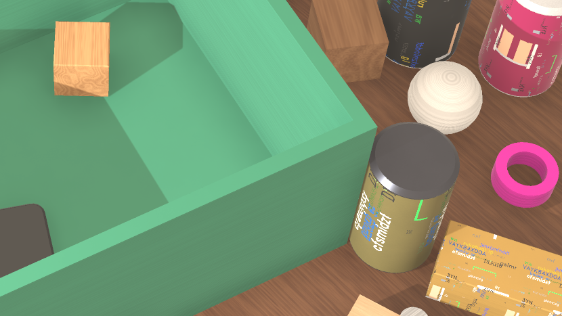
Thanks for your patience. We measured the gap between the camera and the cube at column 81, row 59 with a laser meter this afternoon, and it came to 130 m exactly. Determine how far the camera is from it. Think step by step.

130 m can't be right, so I'll go by the picture.
True span ≈ 4.5 cm
Opposite edges: (53, 58), (109, 59)
Span in the image = √((109 − 53)² + (59 − 58)²) = 56 px
Focal length ≈ 1620 px
Distance = focal length × true span ÷ span in the image = 1620 × 4.5 ÷ 56 = 130.2 cm
